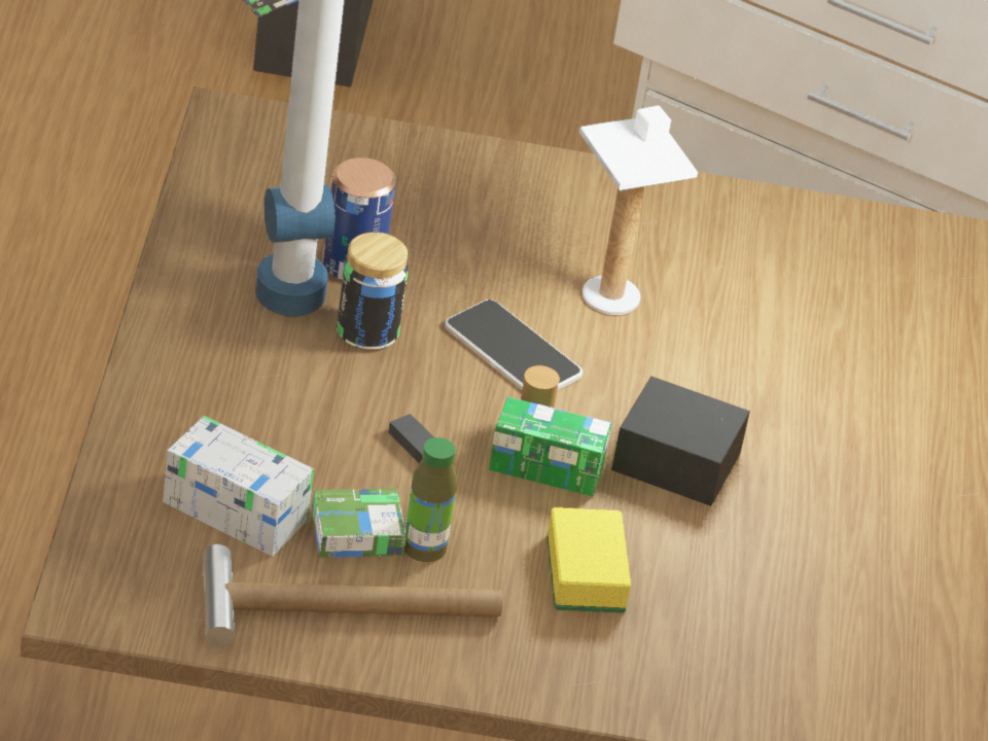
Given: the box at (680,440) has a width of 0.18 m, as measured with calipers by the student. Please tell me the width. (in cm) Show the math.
Physical size = 18.0 cm (from the question)
No estimate is needed, so the answer is 18.0 cm.
